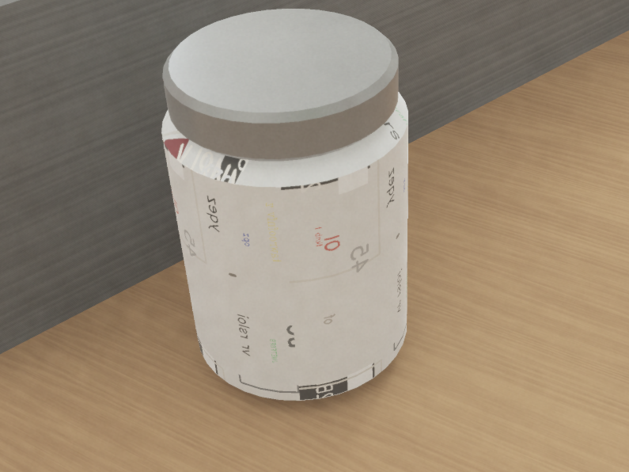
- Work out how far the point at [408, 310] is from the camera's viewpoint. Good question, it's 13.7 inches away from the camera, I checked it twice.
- 13.7 inches
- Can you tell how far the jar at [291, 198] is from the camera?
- 10.2 inches
